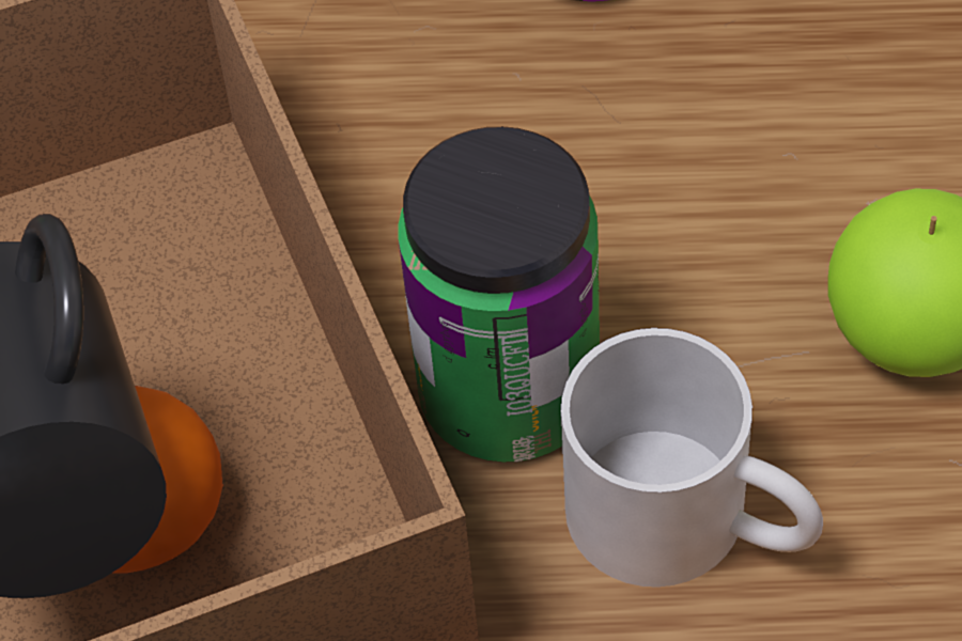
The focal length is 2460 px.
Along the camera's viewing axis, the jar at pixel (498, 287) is 92 cm out.
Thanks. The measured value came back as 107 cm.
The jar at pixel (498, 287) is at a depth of 107 cm.
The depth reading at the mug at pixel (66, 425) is 98 cm.
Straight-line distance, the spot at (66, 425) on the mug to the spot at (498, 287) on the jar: 20 cm.
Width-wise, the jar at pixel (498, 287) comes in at 9 cm.
